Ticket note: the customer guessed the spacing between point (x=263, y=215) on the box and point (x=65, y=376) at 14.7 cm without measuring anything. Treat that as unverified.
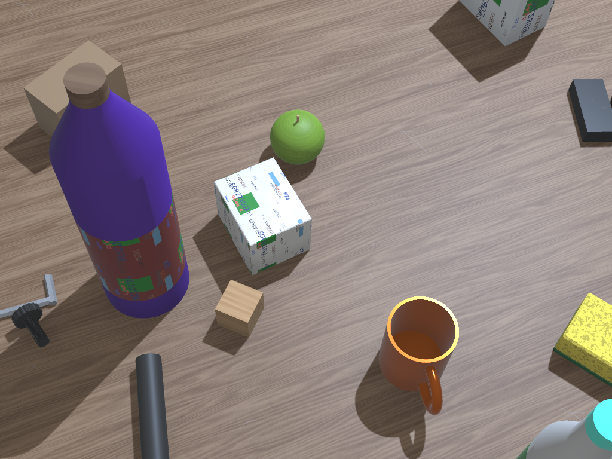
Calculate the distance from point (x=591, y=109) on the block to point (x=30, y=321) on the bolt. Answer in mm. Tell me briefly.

Straight line: 668 millimetres.

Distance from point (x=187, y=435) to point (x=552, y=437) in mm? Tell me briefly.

About 336 millimetres apart.

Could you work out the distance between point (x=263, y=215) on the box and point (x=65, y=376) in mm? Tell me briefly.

Around 249 millimetres.

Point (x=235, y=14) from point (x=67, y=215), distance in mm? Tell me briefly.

About 351 millimetres, straight-line.

